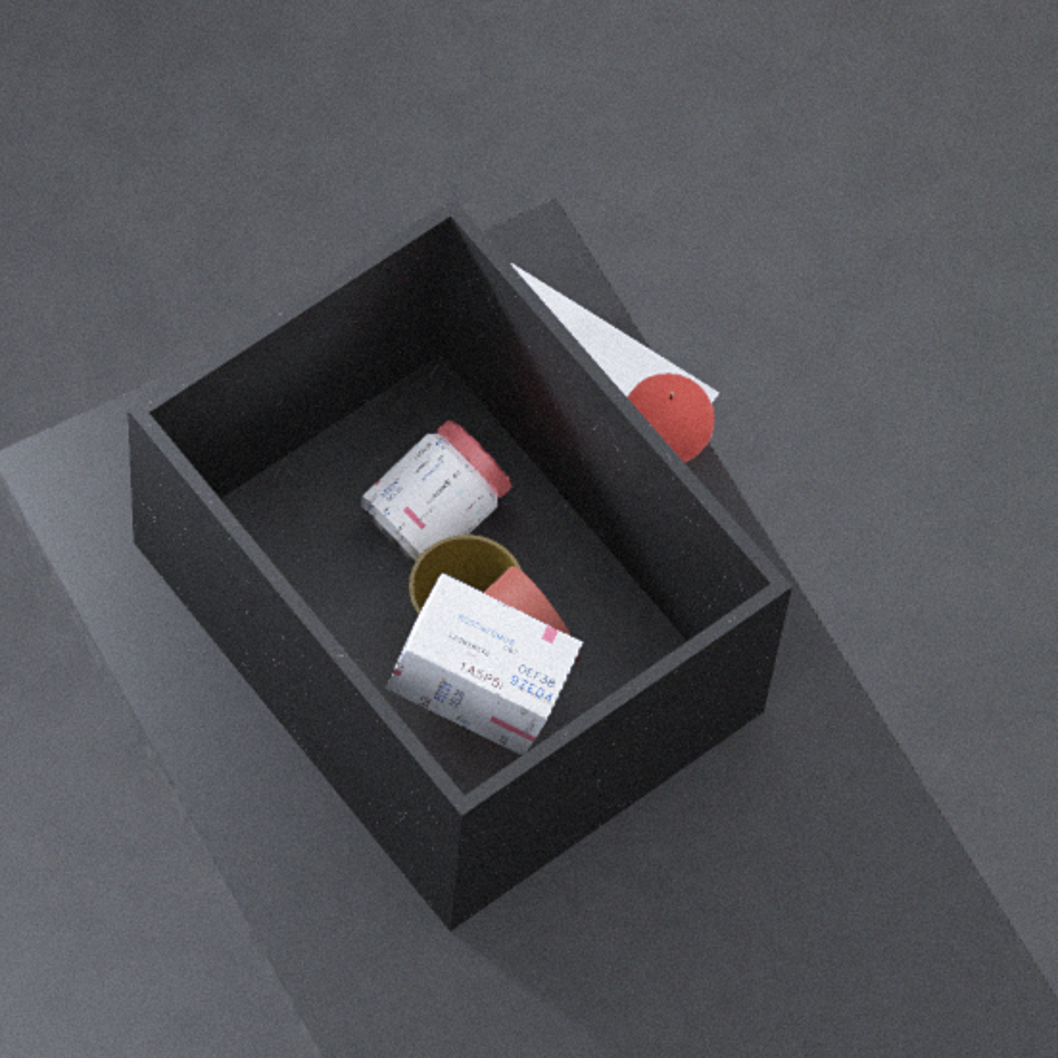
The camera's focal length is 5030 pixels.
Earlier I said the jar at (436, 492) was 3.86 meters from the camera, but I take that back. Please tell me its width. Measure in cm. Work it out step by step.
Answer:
Distance from the camera ≈ 379.6 cm
Endpoints: (390, 540), (481, 449)
Span in the image = √((481 − 390)² + (540 − 449)²) = 129 px
Actual span = distance from the camera × span in the image / focal length = 379.6 × 129 / 5030 = 9.7 cm
